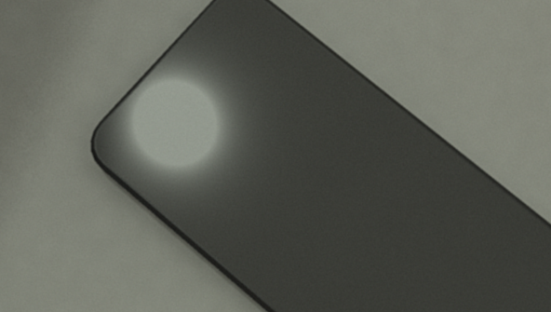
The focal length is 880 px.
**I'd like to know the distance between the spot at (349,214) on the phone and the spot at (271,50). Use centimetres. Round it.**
approx 5 cm

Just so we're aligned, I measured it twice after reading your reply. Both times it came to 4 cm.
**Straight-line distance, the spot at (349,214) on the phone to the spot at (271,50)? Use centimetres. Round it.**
I'll go with the given 4 cm.

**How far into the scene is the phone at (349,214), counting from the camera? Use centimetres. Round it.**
18 cm.

